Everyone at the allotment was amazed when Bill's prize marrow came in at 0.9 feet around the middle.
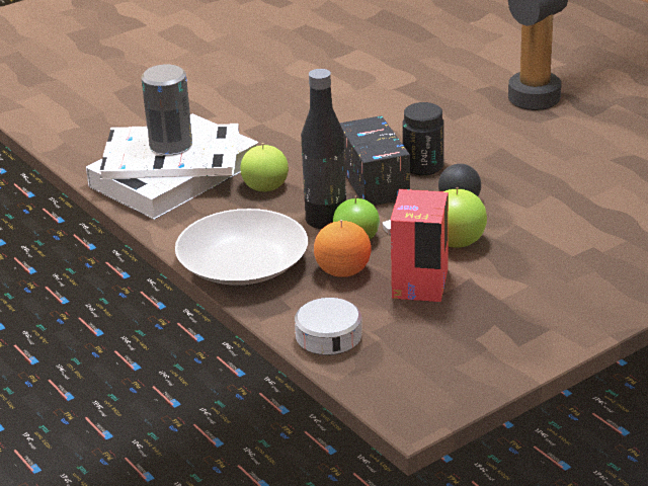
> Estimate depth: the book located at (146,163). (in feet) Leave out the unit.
7.2
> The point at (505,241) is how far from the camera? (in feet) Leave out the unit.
6.8
